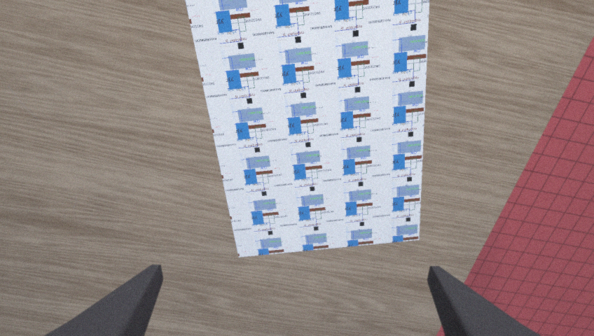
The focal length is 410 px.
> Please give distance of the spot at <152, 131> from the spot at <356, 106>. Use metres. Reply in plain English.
Taking depth into account, the spot at <152, 131> and the spot at <356, 106> are 0.203m apart.
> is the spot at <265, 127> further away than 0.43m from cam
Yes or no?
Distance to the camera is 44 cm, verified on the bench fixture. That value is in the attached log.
Yes.
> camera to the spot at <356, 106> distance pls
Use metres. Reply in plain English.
The depth at the spot at <356, 106> is 0.432m.
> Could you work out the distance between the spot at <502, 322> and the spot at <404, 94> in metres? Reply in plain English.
The straight-line distance between the spot at <502, 322> and the spot at <404, 94> is 0.354m.
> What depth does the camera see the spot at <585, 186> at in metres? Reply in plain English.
The spot at <585, 186> sits 1.353m from the camera.
